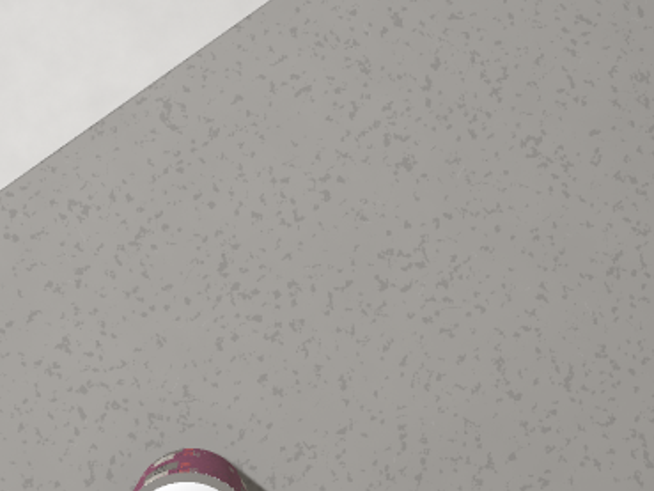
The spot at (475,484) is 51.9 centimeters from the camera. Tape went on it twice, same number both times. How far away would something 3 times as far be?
155.7 centimeters.
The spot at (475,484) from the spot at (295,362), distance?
Roughly 13.9 centimeters.
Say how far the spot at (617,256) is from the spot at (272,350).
Roughly 23.9 centimeters.
